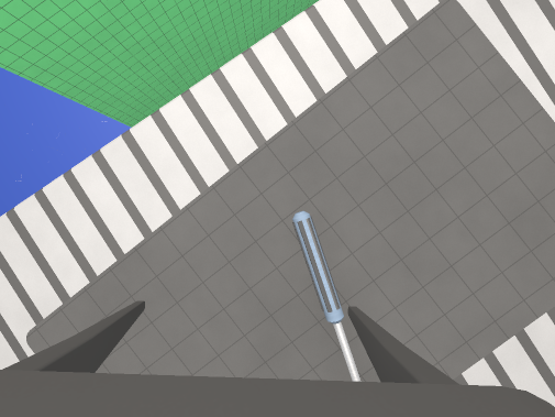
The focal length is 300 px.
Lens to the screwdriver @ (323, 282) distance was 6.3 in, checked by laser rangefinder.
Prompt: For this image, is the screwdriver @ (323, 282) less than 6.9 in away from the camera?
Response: yes

